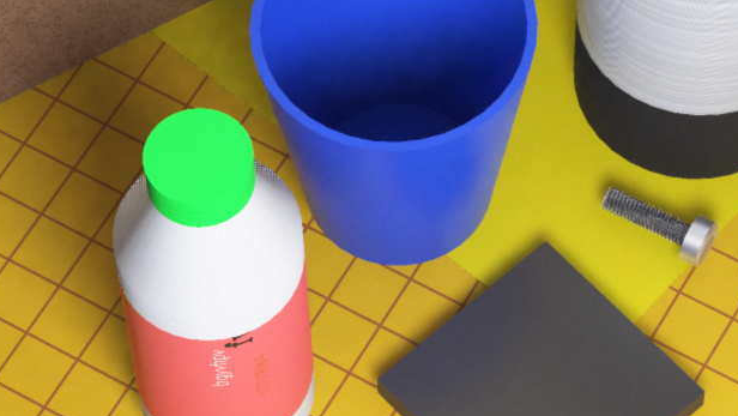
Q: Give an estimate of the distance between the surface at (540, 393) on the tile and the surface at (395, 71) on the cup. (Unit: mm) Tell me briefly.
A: Estimated: 116 mm.
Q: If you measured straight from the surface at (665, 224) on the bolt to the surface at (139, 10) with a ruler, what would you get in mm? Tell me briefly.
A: Roughly 182 mm.
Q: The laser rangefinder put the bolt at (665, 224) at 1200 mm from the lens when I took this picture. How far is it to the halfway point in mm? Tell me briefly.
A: It works out to 600 mm.
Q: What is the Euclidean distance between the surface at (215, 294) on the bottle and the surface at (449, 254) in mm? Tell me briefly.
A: I get 146 mm.
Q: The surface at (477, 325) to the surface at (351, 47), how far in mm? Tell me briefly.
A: It comes to 98 mm.
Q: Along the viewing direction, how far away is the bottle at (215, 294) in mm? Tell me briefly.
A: It's 1081 mm away.
